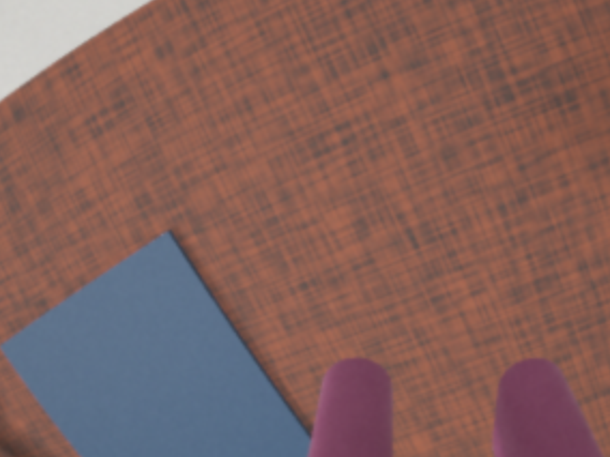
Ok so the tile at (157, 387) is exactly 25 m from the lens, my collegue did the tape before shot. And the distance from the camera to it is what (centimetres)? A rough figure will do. I think there's been a mix-up: it looks like 25 centimeters, not 25 m.
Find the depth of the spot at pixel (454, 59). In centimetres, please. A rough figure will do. 19 centimeters.
